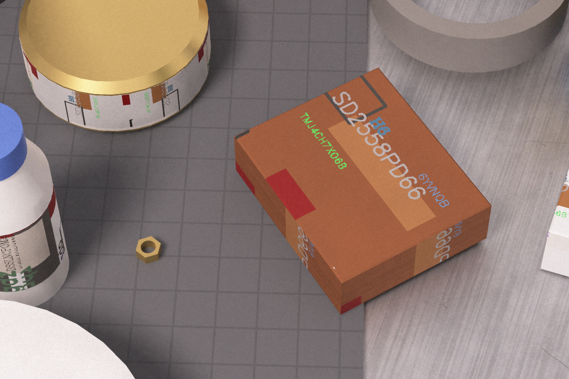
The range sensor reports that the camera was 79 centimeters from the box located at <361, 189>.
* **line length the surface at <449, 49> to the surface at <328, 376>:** 19.5 centimeters
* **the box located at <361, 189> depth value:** 79 centimeters
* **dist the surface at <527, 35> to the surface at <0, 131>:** 29.1 centimeters
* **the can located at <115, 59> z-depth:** 82.5 centimeters
